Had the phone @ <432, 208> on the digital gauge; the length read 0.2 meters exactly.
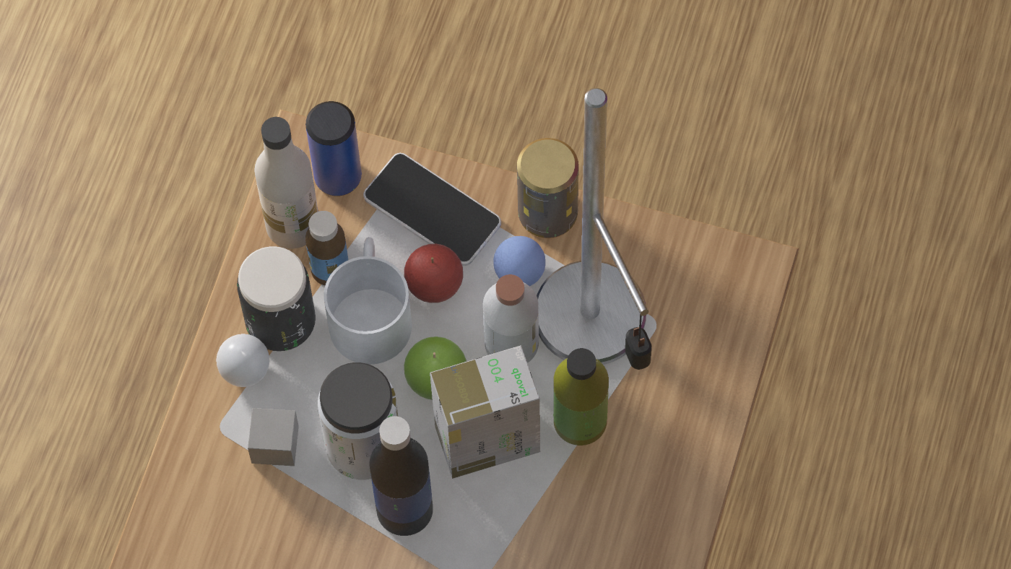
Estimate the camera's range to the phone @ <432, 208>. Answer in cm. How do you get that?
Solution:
Physical size ~ 20.0 cm (given)
Endpoints: (378, 173), (485, 244)
Apparent size = sqrt((485 - 378)**2 + (244 - 173)**2) = 128 px
Focal length ~ 3100 px
Distance = focal length * physical size / apparent size = 3100 * 20.0 / 128 = 484.4 cm
